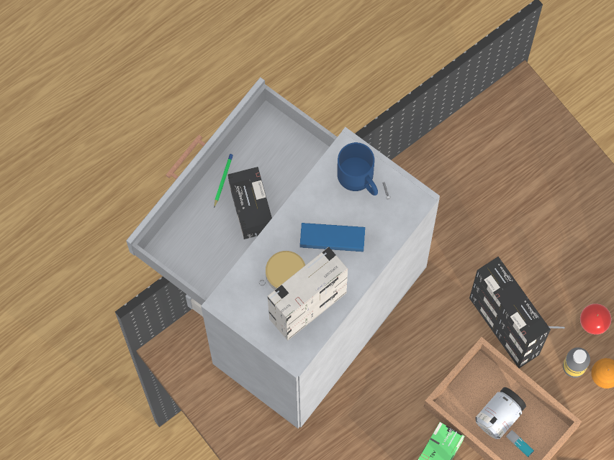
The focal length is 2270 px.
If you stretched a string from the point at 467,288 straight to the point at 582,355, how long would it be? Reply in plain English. Measured point to point, the point at 467,288 and the point at 582,355 are 0.33m apart.
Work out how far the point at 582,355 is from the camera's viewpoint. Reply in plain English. In camera coordinates, the point at 582,355 has a depth of 5.2m.
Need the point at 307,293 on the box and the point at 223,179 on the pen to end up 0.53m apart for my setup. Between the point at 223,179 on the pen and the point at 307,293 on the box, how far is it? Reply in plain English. Measured in 3D, the distance from the point at 307,293 on the box to the point at 223,179 on the pen is 0.49m.
